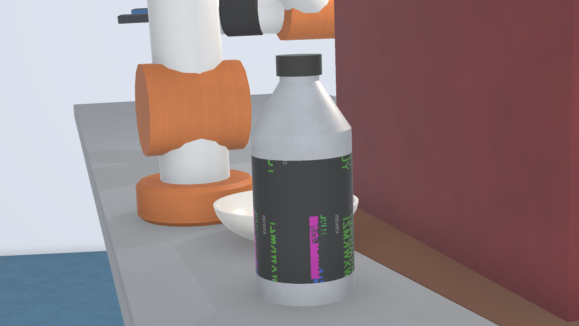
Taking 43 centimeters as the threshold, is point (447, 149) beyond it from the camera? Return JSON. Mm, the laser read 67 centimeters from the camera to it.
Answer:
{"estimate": true}
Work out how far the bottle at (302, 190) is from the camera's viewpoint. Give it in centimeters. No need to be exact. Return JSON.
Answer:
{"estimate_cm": 57}
